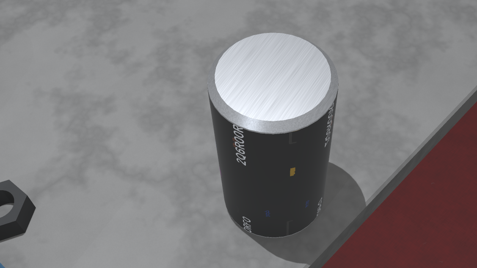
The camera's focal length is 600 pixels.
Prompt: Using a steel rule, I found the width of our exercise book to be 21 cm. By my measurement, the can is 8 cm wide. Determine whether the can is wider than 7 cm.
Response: Yes.

